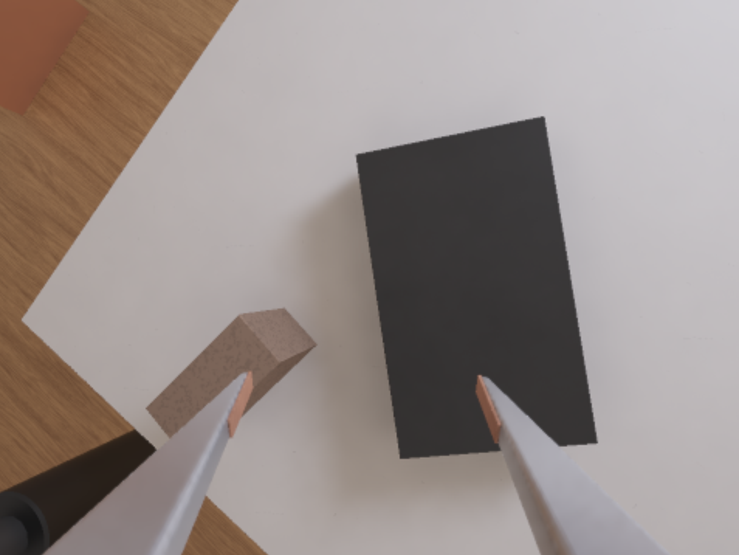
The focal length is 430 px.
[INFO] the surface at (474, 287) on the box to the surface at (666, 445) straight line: 20 centimetres
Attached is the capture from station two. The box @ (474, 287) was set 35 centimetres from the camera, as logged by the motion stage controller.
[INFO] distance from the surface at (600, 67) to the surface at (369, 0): 22 centimetres
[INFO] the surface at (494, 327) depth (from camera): 35 centimetres
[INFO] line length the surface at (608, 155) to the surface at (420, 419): 28 centimetres
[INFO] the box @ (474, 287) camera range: 35 centimetres
